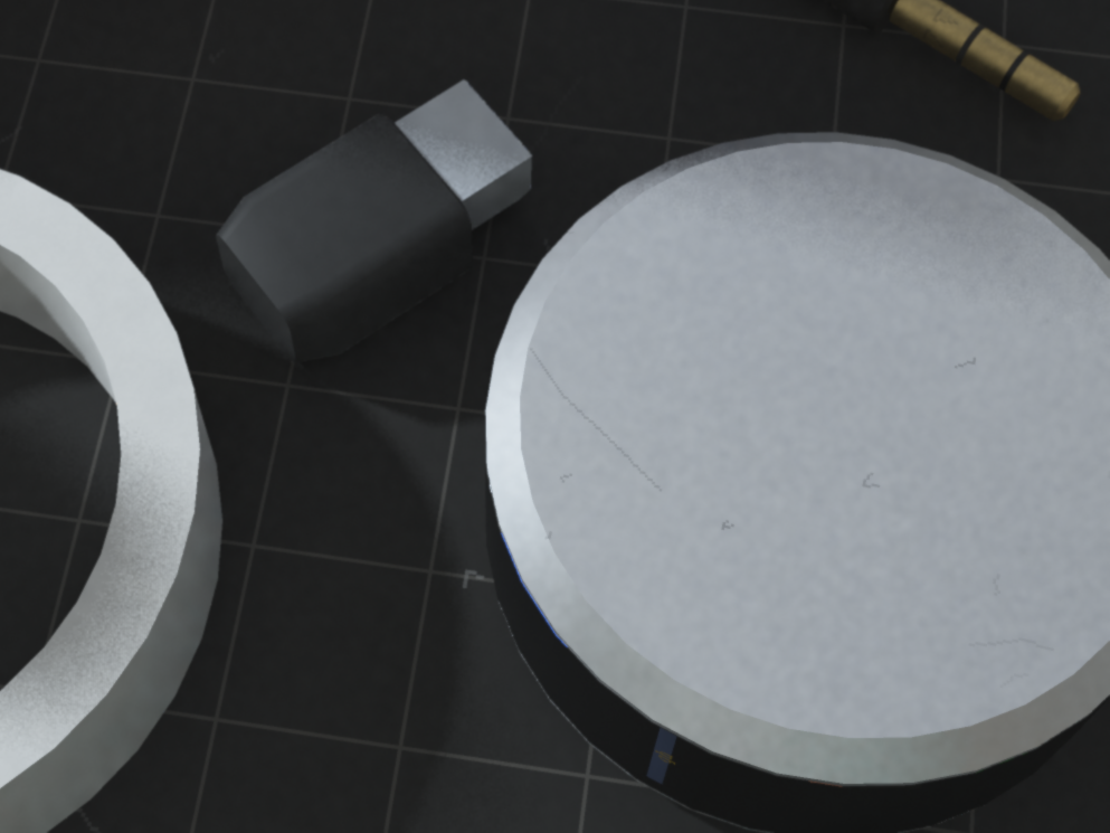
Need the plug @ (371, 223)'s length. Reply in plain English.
Probably 43 millimeters.
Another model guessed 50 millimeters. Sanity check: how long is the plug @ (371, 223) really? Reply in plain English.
Approximately 43 millimeters.
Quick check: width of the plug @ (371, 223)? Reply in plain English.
I'd put it at 25 millimeters.
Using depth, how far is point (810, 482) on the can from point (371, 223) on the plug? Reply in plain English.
Just about 72 millimeters.
